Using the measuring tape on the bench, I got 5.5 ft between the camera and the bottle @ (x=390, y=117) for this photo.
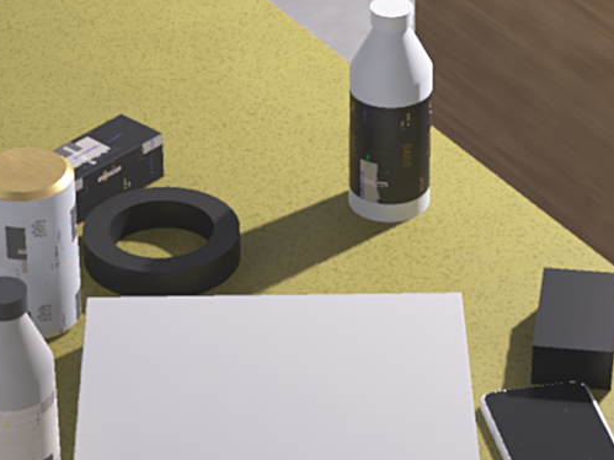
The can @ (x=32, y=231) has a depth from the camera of 5.2 ft.
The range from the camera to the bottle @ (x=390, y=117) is 5.5 ft.
